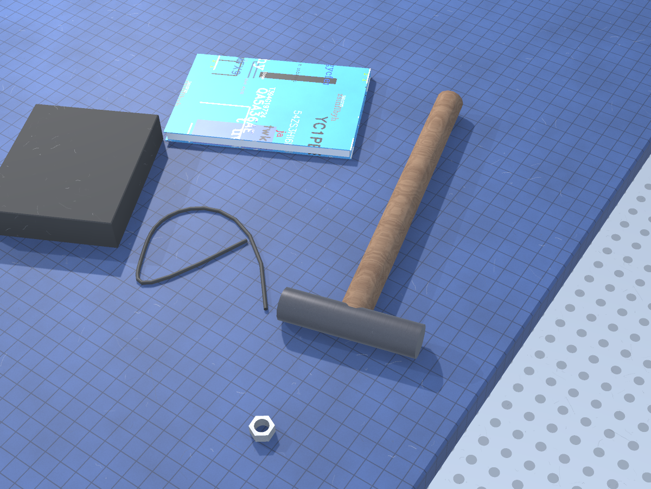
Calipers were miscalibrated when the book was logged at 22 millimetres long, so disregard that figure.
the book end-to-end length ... 175 millimetres.
